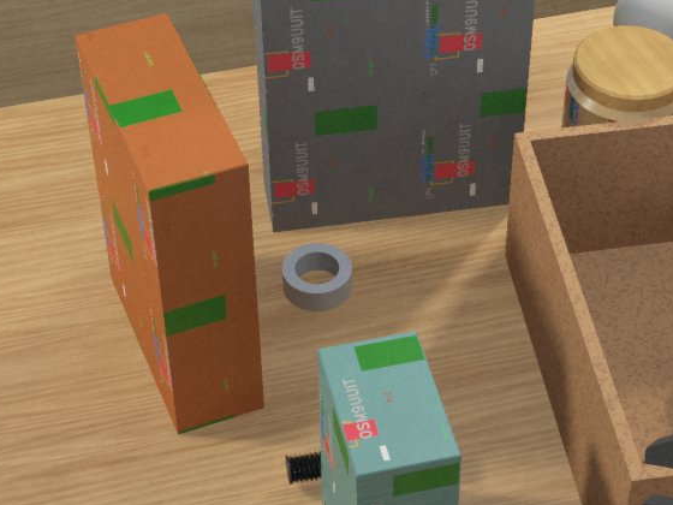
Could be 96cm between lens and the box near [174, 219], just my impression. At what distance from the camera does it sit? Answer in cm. 104.4 centimetres
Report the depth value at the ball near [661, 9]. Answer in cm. 139.4 centimetres
